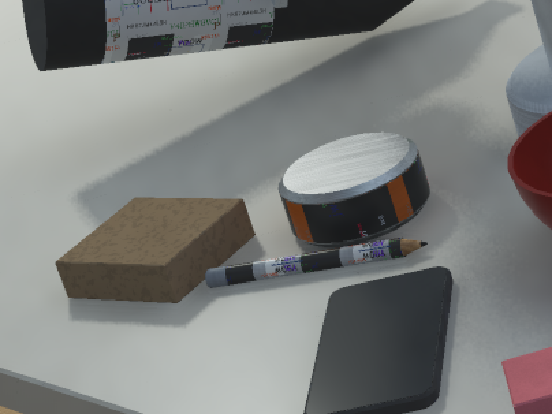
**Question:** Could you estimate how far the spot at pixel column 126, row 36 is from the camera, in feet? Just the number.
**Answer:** 5.3

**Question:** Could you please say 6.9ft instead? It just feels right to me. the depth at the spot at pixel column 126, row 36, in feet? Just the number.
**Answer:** 5.3

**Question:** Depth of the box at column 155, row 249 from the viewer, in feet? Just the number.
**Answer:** 4.6

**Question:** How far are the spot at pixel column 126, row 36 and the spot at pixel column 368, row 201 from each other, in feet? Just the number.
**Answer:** 0.9

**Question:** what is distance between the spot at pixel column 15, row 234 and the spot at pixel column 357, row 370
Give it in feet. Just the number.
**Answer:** 1.3

